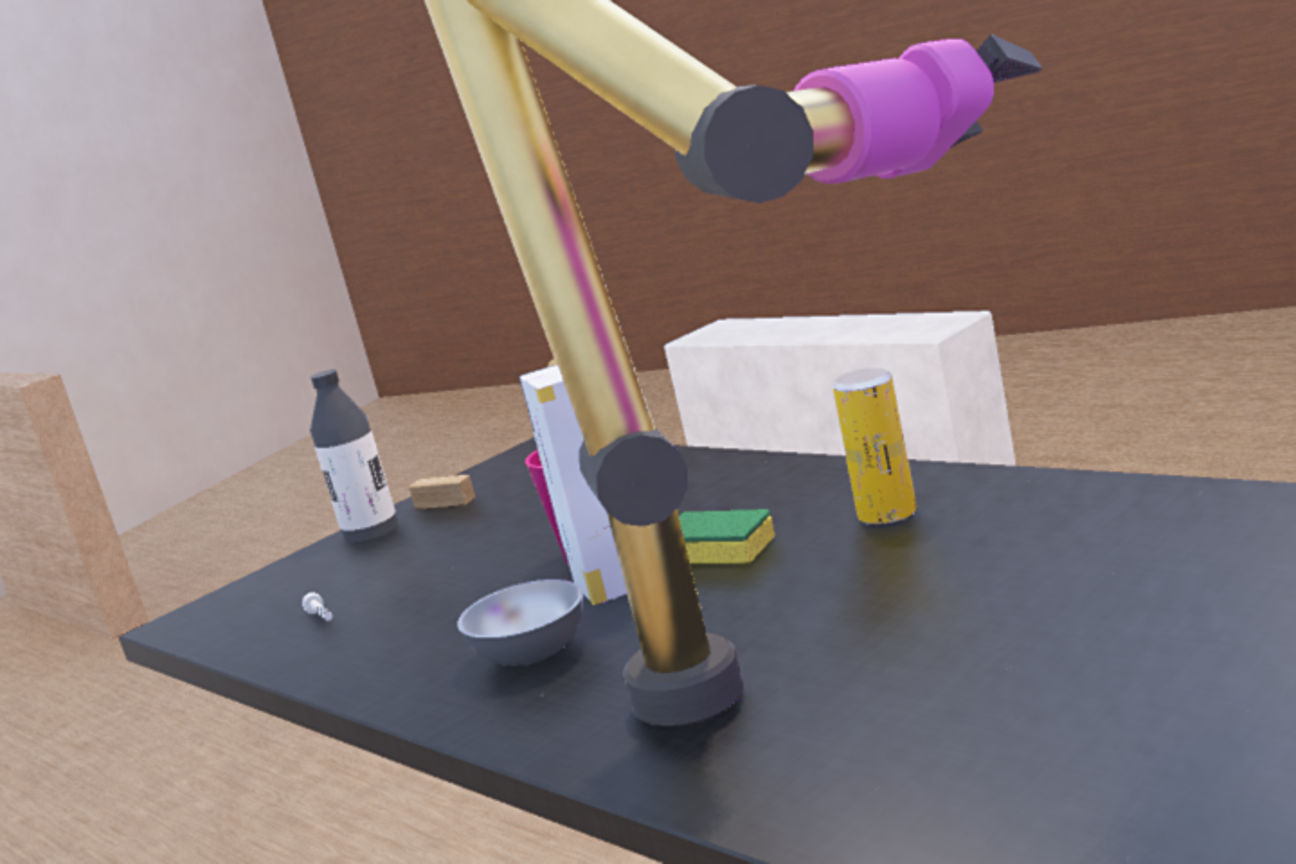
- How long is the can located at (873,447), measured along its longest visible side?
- It comes to about 5.5 inches.
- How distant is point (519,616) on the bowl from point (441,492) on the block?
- Looks like 17 inches.
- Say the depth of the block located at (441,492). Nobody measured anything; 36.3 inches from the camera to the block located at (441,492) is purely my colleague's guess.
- Roughly 61 inches.
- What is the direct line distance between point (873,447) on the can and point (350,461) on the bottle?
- Estimated: 23.9 inches.
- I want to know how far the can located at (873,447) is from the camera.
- Its depth is about 45.9 inches.
